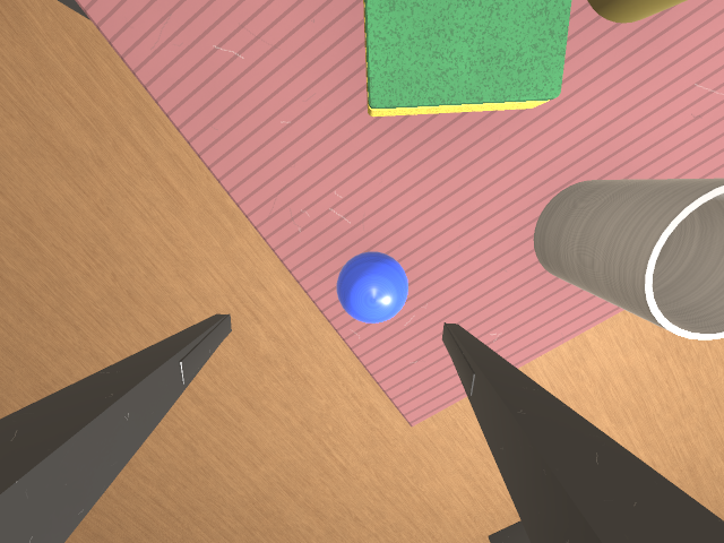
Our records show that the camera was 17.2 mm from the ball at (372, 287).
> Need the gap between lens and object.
17.2 mm can't be right. It looks like about 17.2 cm.
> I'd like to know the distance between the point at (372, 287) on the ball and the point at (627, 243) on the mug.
about 11.9 cm
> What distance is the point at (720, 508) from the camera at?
about 149.4 cm
